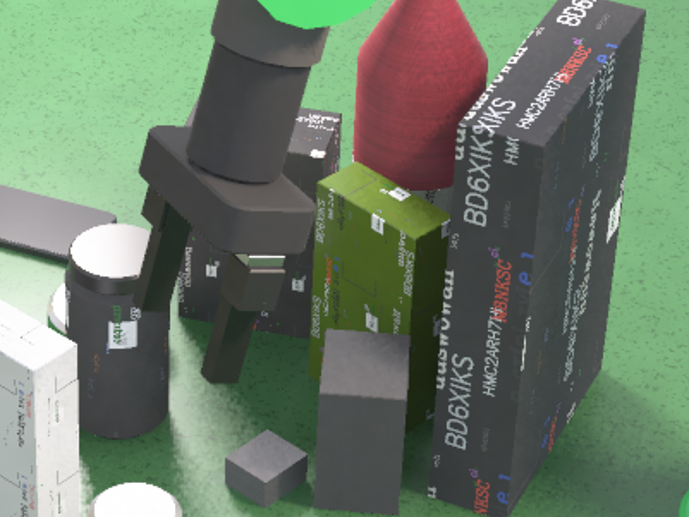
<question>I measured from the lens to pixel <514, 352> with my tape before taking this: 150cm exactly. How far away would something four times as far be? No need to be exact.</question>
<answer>600cm</answer>
